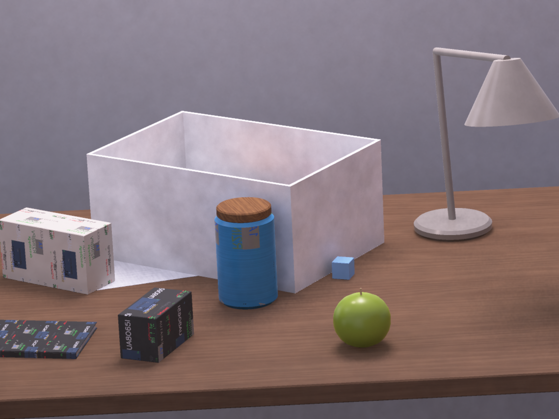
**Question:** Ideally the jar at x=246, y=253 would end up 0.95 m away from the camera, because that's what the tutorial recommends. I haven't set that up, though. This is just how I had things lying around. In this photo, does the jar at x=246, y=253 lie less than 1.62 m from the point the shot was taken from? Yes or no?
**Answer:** No.

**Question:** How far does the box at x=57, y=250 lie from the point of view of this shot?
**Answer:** 4.34 m.

